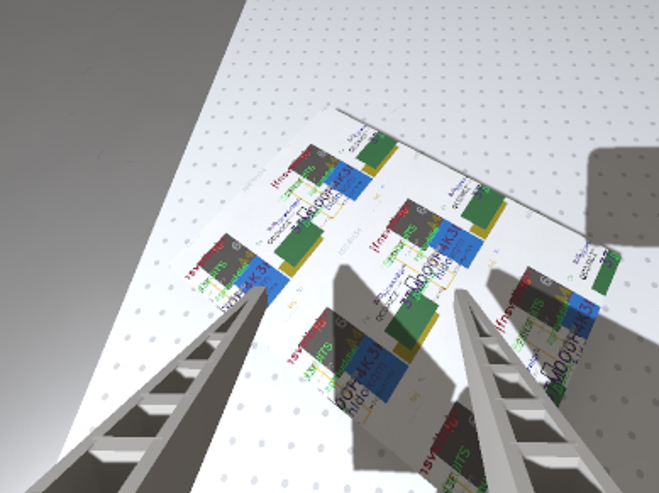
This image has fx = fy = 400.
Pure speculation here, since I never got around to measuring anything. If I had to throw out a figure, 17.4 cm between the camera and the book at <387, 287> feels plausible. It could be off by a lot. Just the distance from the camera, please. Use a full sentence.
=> Seen from the camera, the book at <387, 287> lies at a depth of 19.6 cm.
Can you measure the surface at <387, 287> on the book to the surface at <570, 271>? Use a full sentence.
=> In the real scene, the surface at <387, 287> on the book and the surface at <570, 271> are separated by 8.8 cm, point to point.
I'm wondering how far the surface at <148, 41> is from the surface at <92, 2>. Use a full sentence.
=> The direct distance between the surface at <92, 2> and the surface at <148, 41> works out to 8.9 cm.
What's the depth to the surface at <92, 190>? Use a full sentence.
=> The camera sees the surface at <92, 190> at a depth of 27.3 cm.
